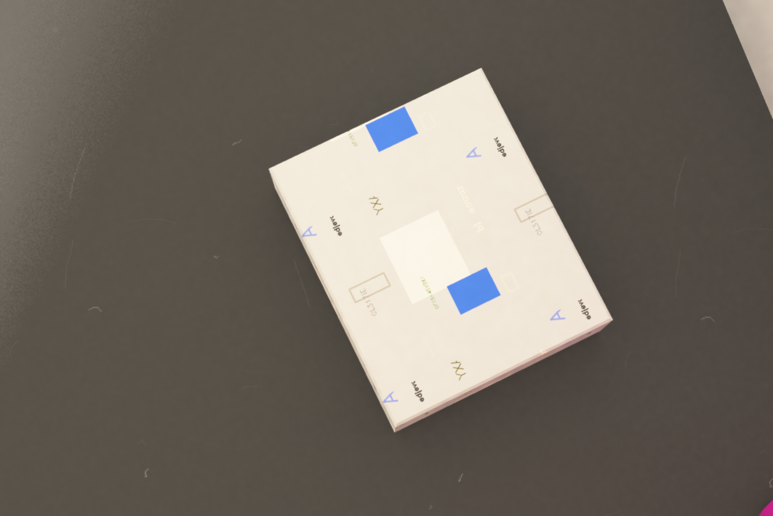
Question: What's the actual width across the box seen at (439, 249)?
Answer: About 72 mm

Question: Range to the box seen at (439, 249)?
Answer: About 432 mm

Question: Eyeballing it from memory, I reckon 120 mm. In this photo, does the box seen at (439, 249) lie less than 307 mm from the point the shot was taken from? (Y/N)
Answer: N

